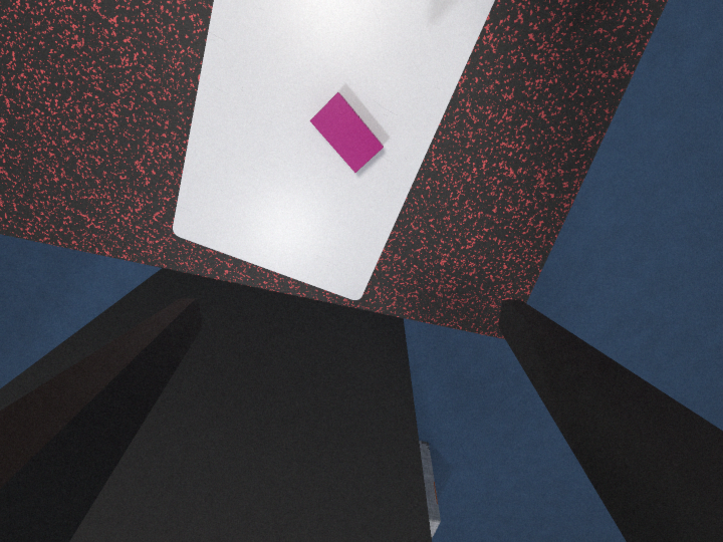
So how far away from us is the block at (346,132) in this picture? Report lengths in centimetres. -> Its depth is about 30.1 cm.
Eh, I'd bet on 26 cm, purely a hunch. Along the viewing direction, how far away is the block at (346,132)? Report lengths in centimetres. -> Close to 30.1 cm.
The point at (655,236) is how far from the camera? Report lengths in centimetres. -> Close to 110.5 cm.
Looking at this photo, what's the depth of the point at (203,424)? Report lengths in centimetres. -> Close to 61.2 cm.
